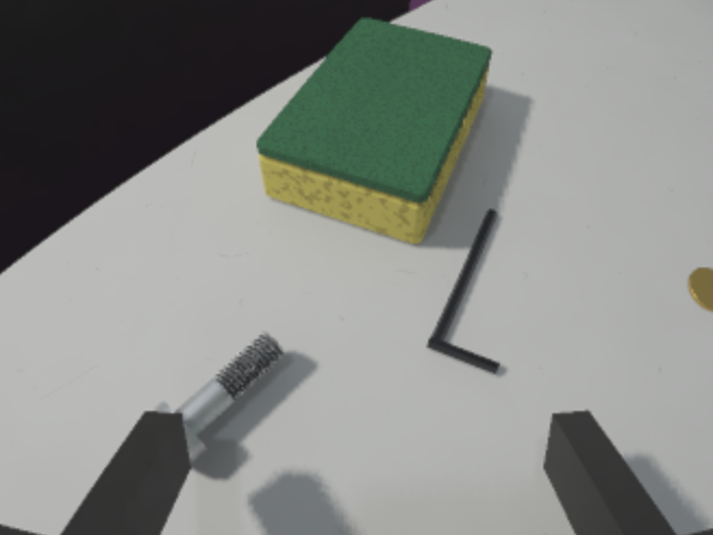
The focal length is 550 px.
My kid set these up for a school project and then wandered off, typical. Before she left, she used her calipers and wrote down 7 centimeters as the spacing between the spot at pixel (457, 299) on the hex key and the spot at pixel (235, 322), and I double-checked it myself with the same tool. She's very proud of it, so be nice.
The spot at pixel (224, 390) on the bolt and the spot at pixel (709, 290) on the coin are 17 centimeters apart.
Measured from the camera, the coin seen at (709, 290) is 17 centimeters away.
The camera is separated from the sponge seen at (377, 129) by 18 centimeters.
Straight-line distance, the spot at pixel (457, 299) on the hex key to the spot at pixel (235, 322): 7 centimeters.
